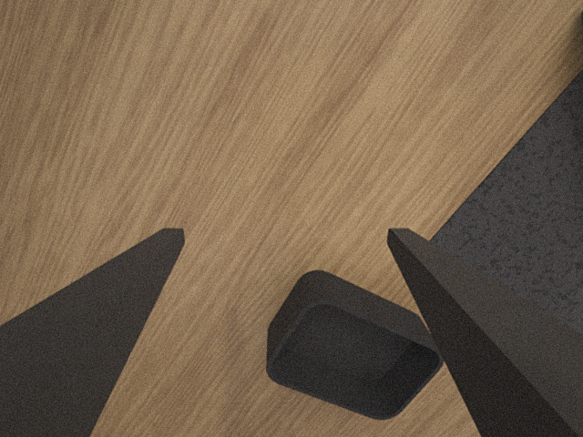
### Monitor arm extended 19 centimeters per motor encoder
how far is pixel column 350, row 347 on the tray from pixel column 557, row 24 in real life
It's about 20.9 centimeters.

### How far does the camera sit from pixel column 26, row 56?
About 15.2 centimeters from the camera.

